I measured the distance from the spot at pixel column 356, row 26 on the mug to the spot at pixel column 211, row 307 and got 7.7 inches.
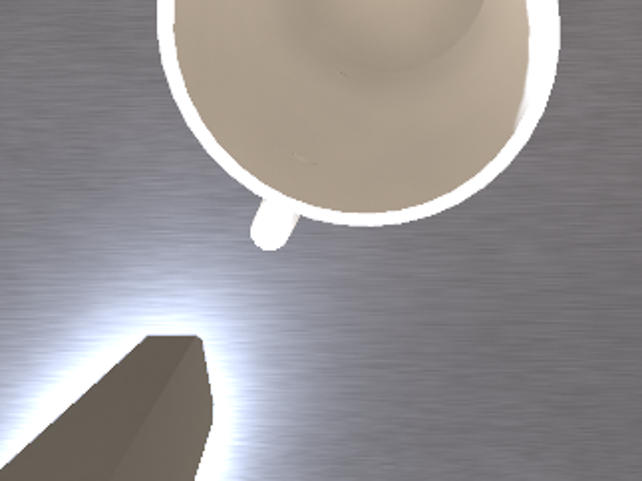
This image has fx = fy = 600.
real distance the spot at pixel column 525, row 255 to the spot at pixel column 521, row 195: 1.5 inches
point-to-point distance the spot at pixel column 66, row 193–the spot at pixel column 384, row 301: 7.5 inches
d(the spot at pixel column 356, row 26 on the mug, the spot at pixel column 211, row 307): 7.7 inches
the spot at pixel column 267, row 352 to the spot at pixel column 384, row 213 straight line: 9.9 inches
